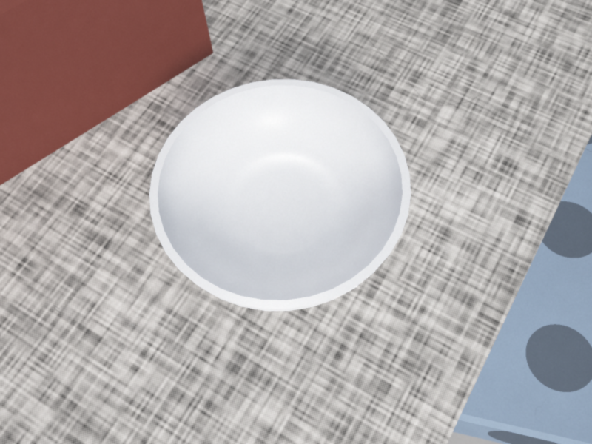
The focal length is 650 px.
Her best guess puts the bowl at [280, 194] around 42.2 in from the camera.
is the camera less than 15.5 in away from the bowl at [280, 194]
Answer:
Yes
